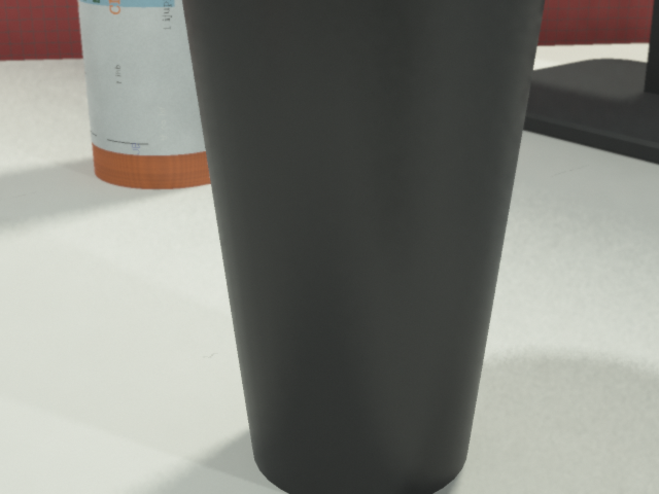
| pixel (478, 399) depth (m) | 0.259 |
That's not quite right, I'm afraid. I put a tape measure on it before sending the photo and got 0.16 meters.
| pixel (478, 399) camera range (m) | 0.16 |
